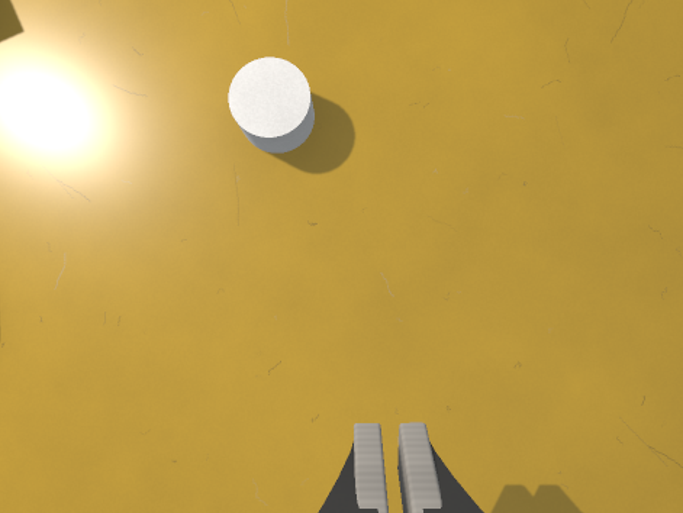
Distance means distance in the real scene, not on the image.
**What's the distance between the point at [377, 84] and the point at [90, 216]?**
About 0.114 metres.

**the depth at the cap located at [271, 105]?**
About 0.177 metres.

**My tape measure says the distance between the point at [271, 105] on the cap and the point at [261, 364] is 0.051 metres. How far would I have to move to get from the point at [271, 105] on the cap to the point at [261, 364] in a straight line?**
0.051 metres.

